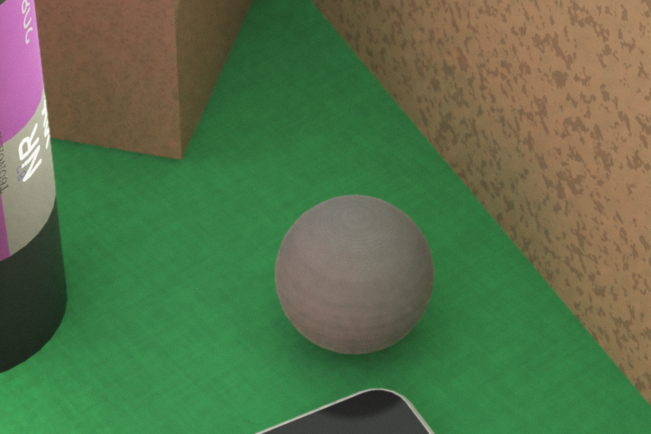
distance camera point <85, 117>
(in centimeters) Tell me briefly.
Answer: Maybe 54.8 cm.
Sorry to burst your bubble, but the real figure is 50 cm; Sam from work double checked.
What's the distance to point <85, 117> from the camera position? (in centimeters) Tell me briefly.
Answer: According to the information above, 50 cm.
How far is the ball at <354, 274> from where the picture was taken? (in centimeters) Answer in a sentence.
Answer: The depth is 42.4 cm.
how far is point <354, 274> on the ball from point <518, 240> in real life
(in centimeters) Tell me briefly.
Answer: Straight line: 7 cm.
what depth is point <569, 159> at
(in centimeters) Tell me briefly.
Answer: 43.9 cm from the camera.
